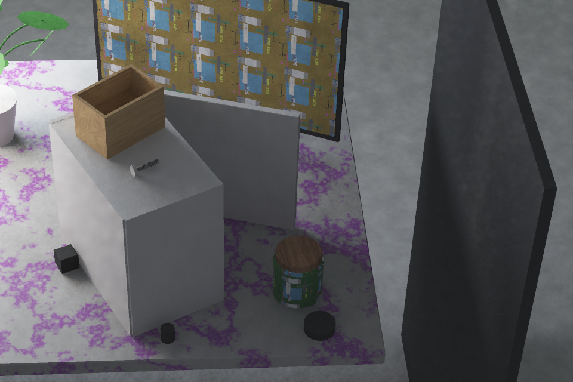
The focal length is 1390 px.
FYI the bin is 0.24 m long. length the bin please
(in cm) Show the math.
Real size = 24.0 cm (from the question)
There's nothing to calculate: the length is 24.0 cm.
